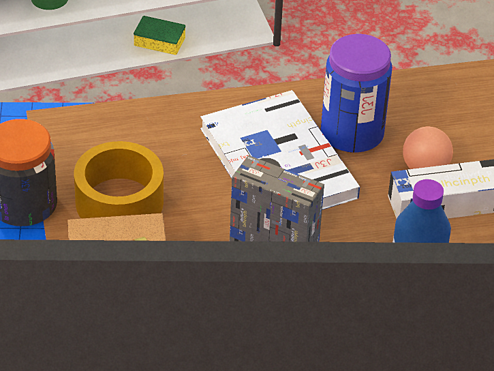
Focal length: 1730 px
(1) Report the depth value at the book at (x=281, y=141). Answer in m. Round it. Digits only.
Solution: 2
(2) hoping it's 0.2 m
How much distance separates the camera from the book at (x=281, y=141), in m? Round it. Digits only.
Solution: 2
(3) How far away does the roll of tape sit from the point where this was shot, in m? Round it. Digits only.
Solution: 2
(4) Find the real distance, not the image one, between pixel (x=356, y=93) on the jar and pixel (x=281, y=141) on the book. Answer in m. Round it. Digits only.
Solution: 0.1
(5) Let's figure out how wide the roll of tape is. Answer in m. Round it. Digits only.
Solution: 0.1
